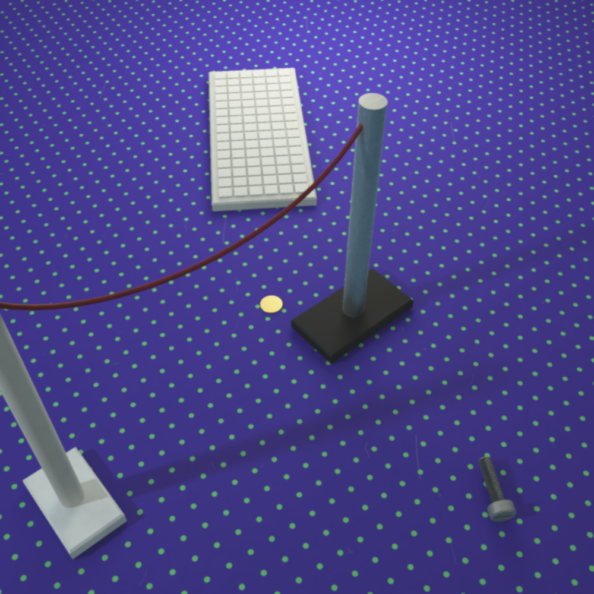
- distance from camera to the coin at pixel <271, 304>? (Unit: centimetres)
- 79.8 centimetres
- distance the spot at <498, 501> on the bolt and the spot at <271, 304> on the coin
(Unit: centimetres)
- 31.5 centimetres
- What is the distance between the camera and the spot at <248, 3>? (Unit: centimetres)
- 125.8 centimetres
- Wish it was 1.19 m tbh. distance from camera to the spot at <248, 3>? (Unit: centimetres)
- 125.8 centimetres
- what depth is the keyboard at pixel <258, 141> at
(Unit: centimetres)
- 97.4 centimetres
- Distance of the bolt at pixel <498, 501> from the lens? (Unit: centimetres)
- 62.4 centimetres
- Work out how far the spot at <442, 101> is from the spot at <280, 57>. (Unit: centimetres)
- 26.8 centimetres
